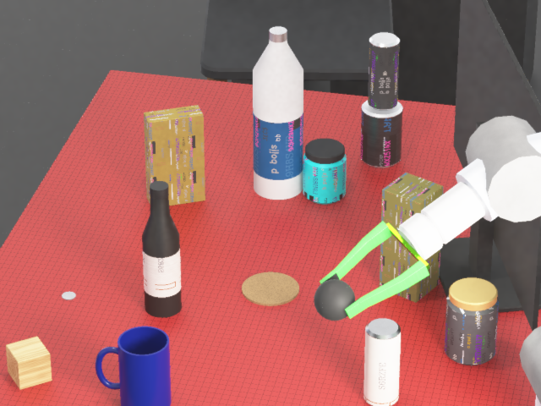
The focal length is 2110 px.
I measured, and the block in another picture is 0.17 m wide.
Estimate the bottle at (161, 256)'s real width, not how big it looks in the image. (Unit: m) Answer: 0.06 m.
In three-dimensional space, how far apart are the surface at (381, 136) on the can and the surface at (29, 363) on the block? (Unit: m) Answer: 0.87 m.
